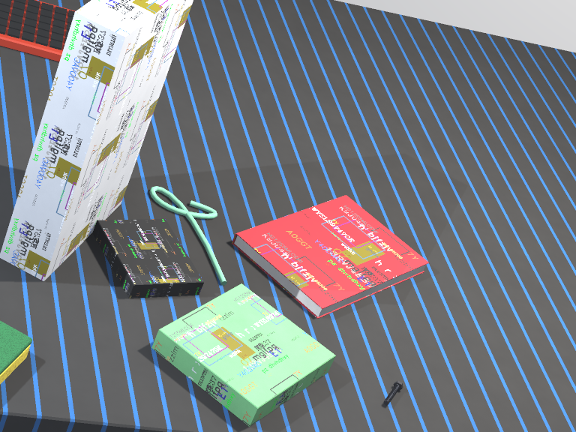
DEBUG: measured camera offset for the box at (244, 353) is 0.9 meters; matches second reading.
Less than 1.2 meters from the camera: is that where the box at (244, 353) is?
yes
